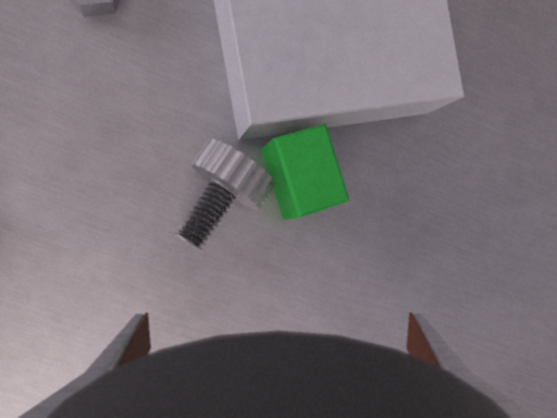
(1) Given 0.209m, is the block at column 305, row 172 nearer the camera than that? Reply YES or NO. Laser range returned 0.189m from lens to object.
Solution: YES.
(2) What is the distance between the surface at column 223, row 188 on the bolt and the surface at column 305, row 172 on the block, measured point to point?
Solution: The direct distance between the surface at column 223, row 188 on the bolt and the surface at column 305, row 172 on the block works out to 0.032m.
